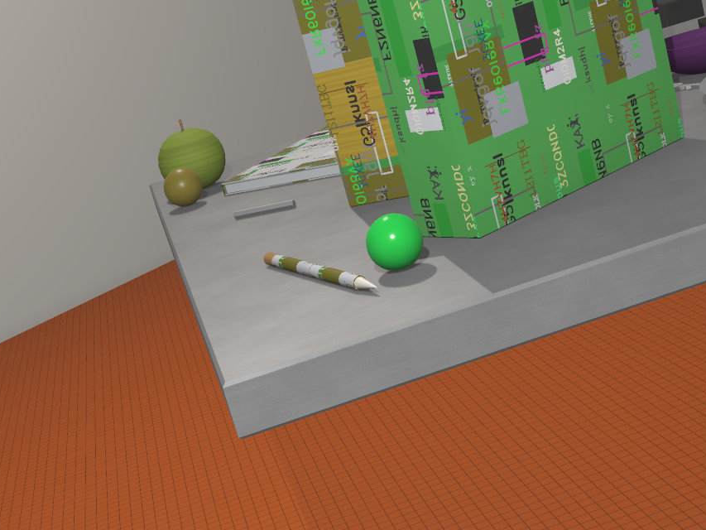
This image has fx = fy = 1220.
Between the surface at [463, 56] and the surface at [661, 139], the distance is 0.178 m.
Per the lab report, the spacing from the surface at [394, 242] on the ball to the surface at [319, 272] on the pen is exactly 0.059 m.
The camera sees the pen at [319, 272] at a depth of 0.707 m.
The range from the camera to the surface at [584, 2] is 0.751 m.
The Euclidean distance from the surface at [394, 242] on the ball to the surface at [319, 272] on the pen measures 0.059 m.
